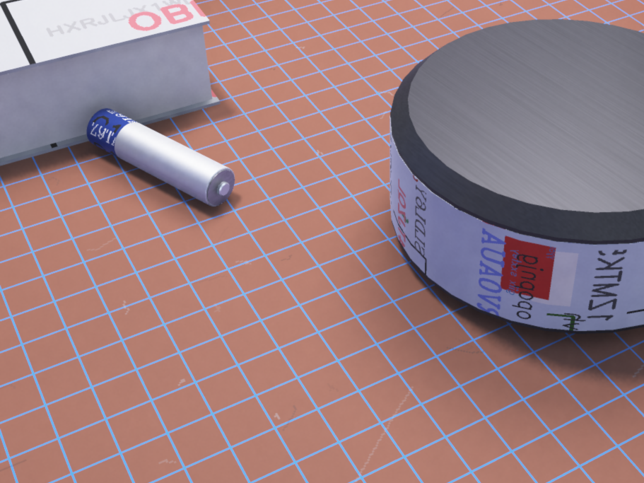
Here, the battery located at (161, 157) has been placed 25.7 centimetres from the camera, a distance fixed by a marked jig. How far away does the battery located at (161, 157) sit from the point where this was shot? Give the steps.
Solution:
Distance from the camera ≈ 25.7 cm, as given
So the depth is 25.7 cm.
